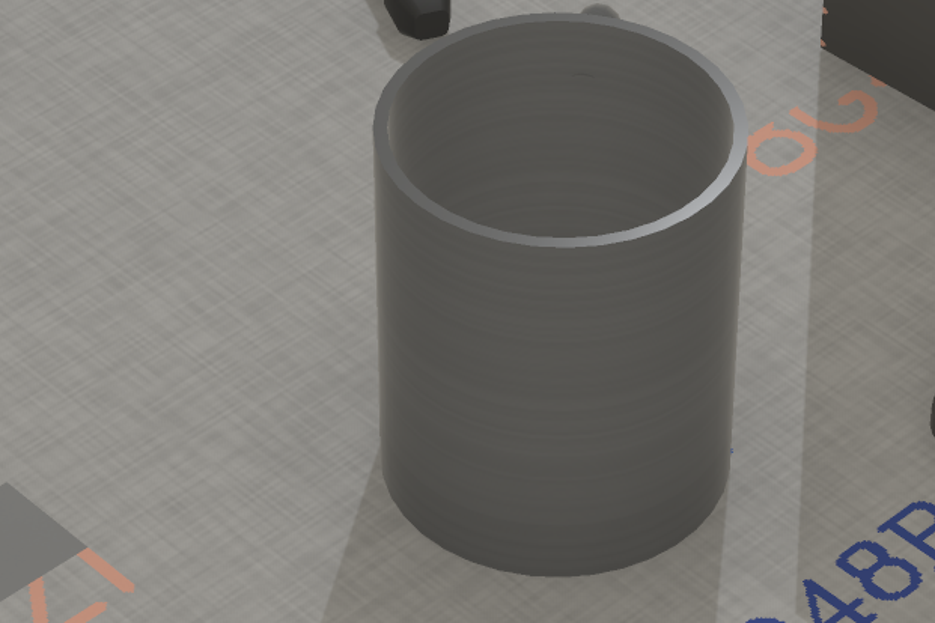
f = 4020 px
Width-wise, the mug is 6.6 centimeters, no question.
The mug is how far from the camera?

71.2 centimeters

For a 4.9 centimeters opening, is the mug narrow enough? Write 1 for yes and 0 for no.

0

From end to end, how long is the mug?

10.5 centimeters

